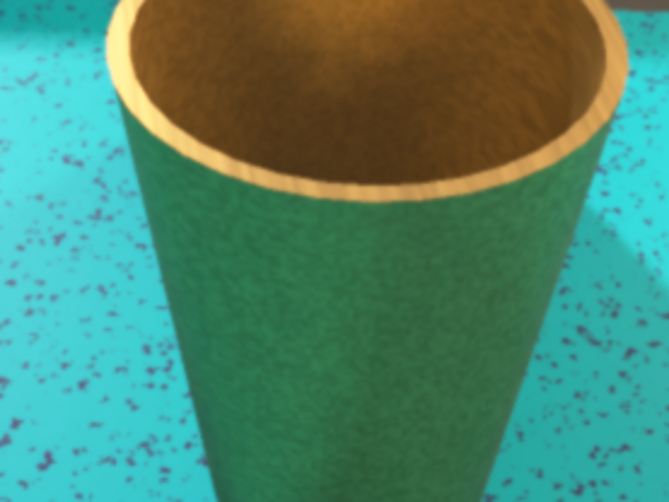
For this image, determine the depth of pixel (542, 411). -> The range from the camera to pixel (542, 411) is 27.6 cm.
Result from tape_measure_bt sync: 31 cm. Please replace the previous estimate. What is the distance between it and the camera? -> The distance from the camera to pixel (542, 411) is 31 cm.
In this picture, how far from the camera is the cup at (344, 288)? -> The cup at (344, 288) sits 21.2 cm from the camera.
